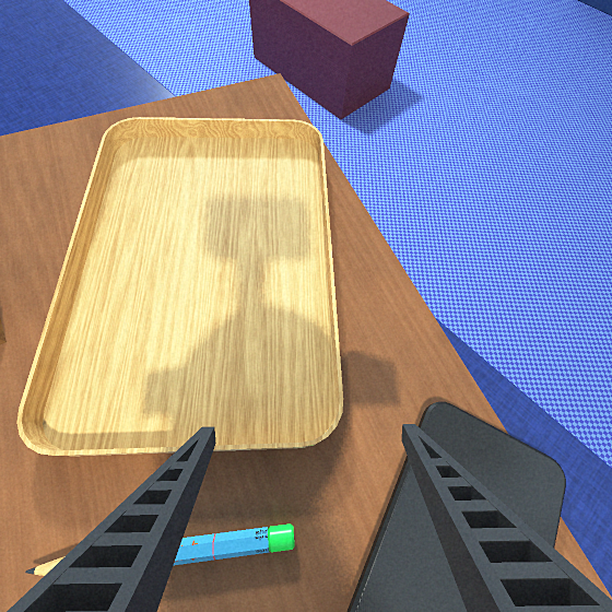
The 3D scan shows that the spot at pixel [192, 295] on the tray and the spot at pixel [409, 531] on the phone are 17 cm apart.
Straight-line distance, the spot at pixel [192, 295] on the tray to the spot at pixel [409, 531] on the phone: 17 cm.
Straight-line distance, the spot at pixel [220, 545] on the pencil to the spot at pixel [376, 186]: 109 cm.
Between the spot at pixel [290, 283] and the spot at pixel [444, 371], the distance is 11 cm.
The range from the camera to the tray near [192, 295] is 21 cm.
